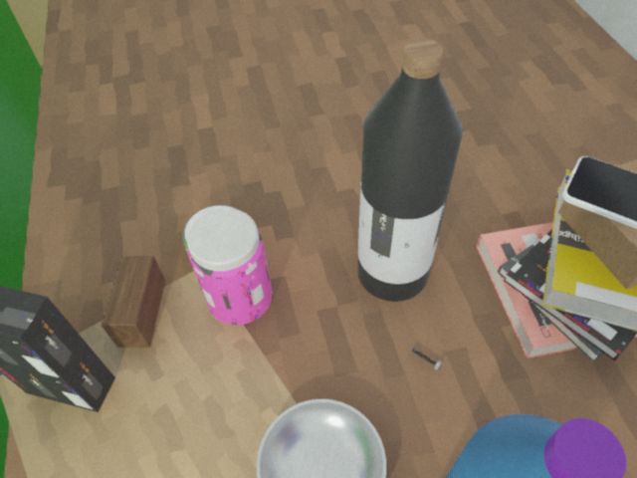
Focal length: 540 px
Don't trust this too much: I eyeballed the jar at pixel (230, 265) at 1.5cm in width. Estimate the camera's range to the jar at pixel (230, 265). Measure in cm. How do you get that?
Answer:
True span ≈ 7.4 cm
Opposite edges: (197, 278), (265, 255)
Span in pixels = √((265 − 197)² + (278 − 255)²) = 72 px
Depth = focal length × true span ÷ span in pixels = 540 × 7.4 ÷ 72 = 55.5 cm
